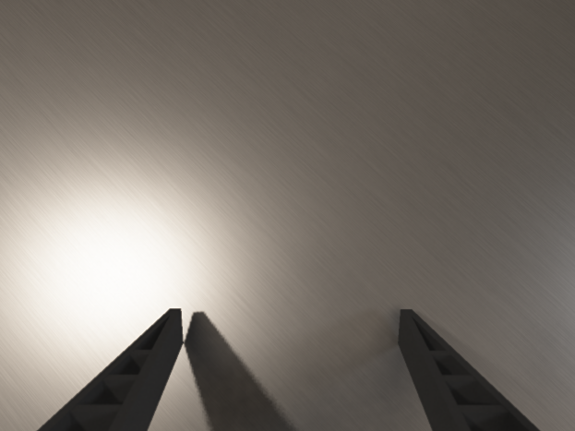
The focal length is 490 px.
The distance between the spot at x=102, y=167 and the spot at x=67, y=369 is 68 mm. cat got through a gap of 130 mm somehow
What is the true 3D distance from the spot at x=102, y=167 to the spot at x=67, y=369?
68 mm
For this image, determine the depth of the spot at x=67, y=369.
Around 158 mm
